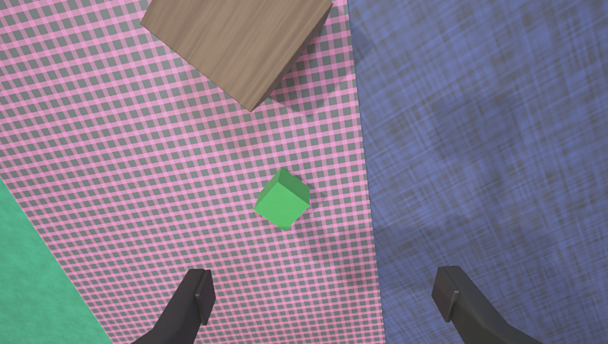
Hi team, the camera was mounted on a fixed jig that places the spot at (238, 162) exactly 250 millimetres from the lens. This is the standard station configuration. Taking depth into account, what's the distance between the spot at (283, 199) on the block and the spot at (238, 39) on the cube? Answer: ~126 millimetres.
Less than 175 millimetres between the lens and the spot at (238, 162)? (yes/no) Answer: No.
